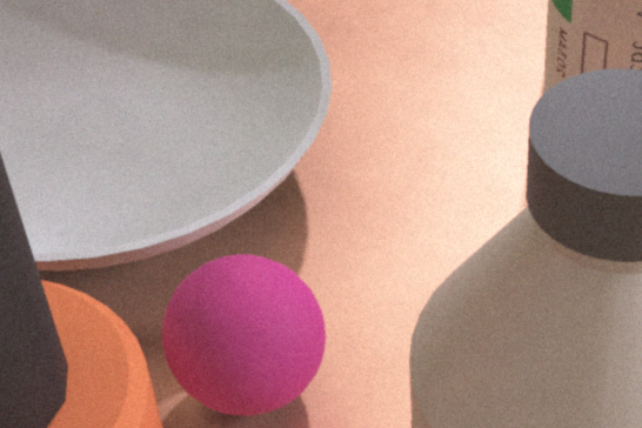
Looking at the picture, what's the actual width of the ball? 1.6 inches.
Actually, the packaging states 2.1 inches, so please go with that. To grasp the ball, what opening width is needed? 2.1 inches.
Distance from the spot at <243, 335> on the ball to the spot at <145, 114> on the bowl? 7.2 inches.
